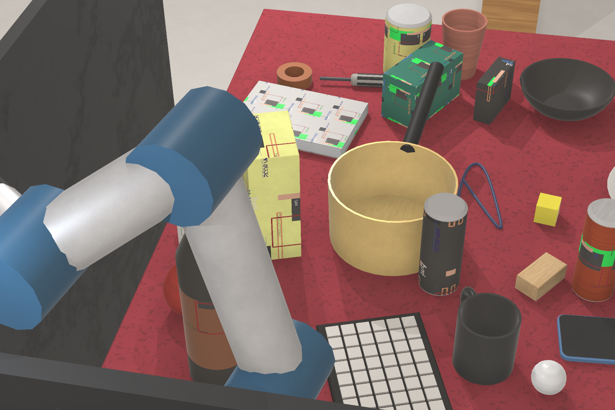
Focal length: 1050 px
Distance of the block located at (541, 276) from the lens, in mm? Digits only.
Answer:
1327
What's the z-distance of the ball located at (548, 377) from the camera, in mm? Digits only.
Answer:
1188
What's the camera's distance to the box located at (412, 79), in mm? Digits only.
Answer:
1572
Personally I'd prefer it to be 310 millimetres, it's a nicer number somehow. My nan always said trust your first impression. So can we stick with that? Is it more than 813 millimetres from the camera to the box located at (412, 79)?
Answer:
yes
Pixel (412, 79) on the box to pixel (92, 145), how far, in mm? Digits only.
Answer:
521
